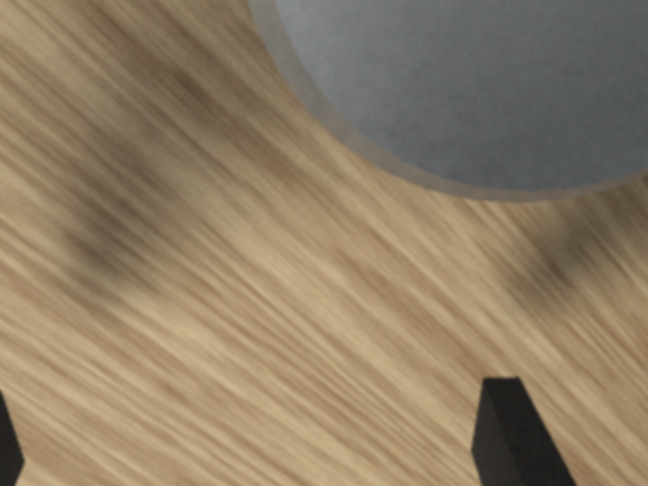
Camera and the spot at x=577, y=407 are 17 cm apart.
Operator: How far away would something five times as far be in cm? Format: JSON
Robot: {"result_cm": 85}
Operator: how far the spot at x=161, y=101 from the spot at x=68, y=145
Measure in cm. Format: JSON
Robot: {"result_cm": 2.2}
